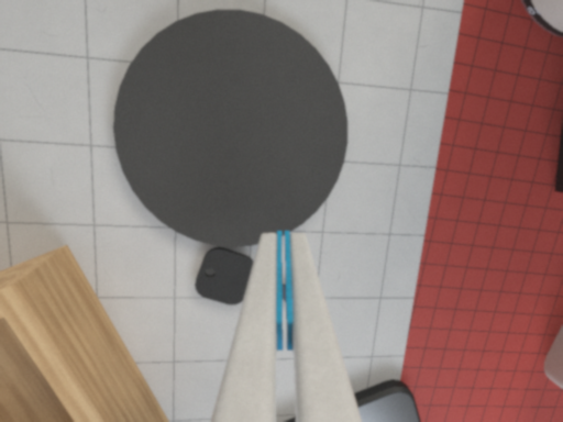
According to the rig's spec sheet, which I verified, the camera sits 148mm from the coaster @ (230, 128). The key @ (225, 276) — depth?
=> 163mm.
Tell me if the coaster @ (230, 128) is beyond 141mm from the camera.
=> Yes.
